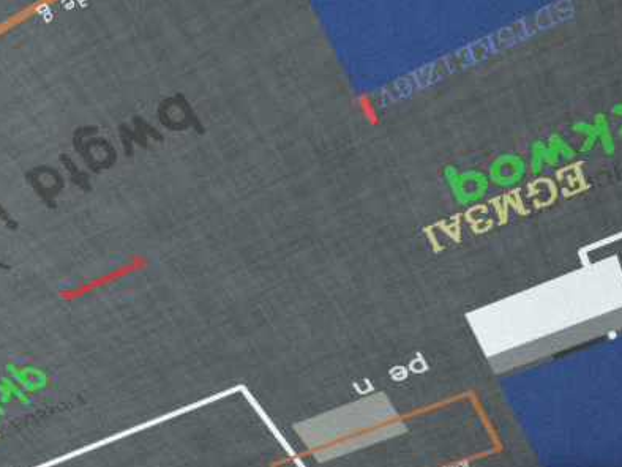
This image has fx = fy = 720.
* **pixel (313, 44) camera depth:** 25 cm.
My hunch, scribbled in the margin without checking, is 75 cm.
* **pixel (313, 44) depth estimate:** 25 cm.
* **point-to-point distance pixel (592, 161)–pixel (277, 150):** 12.1 cm.
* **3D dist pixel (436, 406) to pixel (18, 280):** 20.2 cm.
